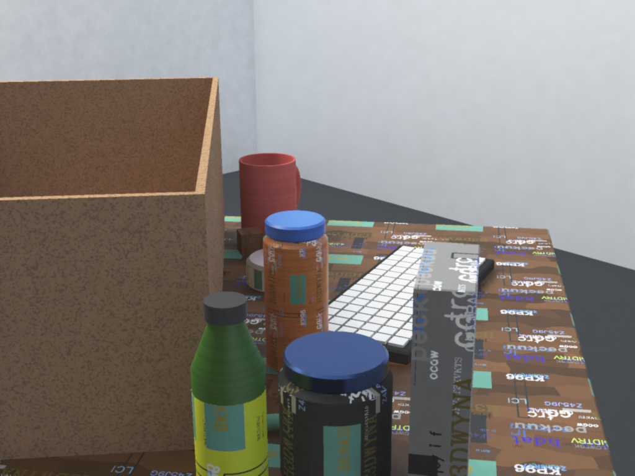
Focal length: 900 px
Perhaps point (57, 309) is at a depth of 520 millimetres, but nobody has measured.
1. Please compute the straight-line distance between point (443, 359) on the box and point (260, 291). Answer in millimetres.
Somewhere around 511 millimetres.
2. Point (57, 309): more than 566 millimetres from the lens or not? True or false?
True.
